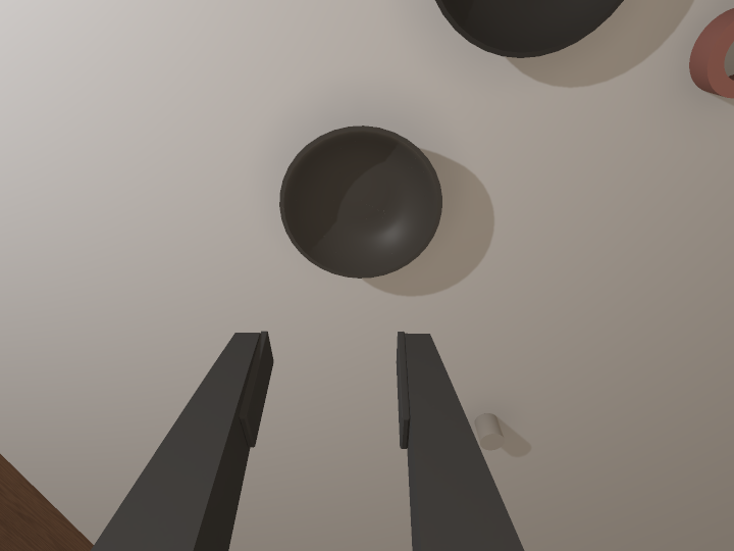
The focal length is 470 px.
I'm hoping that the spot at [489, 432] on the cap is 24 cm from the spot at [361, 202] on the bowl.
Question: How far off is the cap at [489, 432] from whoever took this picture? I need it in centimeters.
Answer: Depth: 46.1 cm.

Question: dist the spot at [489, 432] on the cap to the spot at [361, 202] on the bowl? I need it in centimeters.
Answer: Around 26.2 cm, point to point.

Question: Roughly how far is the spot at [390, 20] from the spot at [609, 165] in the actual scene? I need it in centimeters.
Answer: I'd say 18.9 cm.

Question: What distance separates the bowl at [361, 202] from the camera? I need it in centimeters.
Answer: Roughly 35.8 cm.

